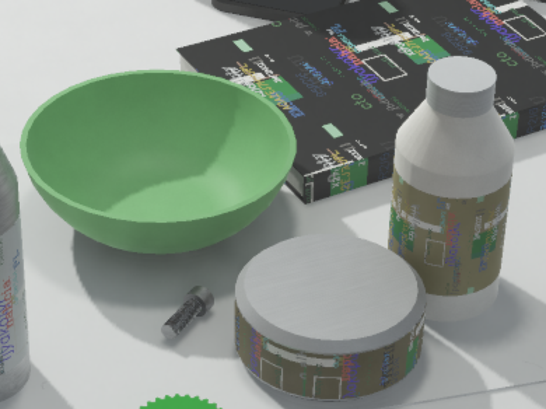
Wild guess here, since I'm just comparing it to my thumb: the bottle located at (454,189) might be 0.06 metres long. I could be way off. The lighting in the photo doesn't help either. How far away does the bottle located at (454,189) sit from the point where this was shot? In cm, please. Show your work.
Real span ≈ 12.4 cm
Opposite edges: (435, 320), (465, 56)
Span in the image = sqrt((465 - 435)^2 + (320 - 56)^2) = 266 px
Focal length ≈ 1990 px
Distance from the camera = focal length * real span / span in the image = 1990 * 12.4 / 266 = 92.8 cm
